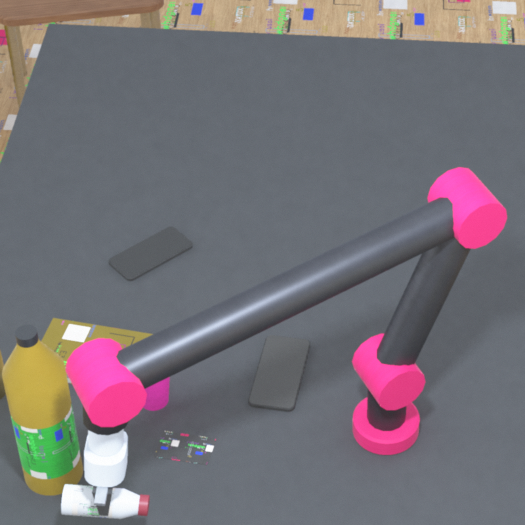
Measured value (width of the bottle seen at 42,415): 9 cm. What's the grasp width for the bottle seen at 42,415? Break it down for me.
Real size = 9.0 cm (from the question)
No estimate is needed, so the answer is 9.0 cm.
